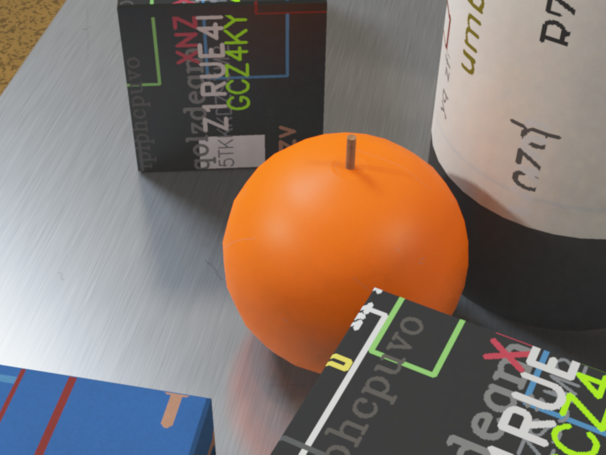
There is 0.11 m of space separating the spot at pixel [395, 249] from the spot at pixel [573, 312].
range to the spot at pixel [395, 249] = 0.367 m
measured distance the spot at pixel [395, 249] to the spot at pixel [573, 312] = 0.11 m
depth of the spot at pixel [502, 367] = 0.291 m
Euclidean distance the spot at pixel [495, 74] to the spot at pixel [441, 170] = 0.069 m
